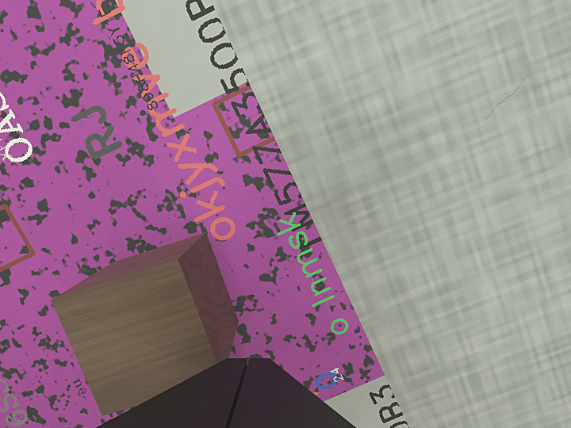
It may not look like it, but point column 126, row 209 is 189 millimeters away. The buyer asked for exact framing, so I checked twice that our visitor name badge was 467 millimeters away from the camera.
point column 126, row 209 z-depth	189 millimeters
